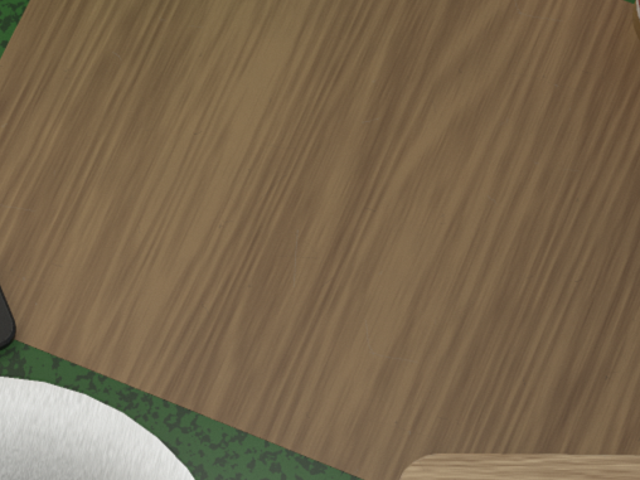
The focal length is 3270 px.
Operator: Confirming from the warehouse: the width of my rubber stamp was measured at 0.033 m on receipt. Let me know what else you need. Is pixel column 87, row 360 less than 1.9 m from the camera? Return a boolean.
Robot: True
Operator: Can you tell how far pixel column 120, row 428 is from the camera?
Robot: 1.6 m
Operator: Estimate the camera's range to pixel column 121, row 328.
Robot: 1.6 m
